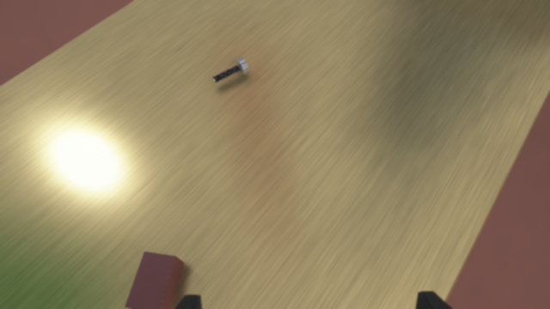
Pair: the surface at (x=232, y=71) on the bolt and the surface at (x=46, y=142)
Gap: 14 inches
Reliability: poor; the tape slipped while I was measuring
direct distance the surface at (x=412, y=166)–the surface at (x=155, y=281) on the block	9.6 inches
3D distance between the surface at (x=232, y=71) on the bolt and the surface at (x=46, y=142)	8.4 inches
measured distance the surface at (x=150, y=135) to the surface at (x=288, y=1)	10.5 inches
